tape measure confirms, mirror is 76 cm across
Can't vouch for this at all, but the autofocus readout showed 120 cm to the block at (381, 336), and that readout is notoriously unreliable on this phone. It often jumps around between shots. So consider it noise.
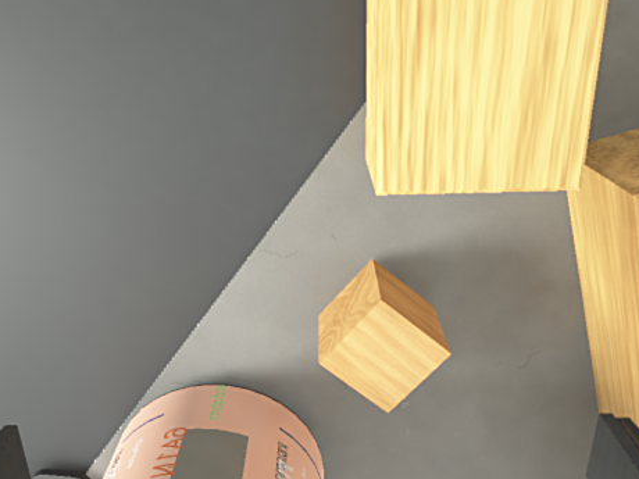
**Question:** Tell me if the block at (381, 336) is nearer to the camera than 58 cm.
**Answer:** Yep

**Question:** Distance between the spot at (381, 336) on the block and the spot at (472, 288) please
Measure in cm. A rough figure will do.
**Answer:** 4 cm

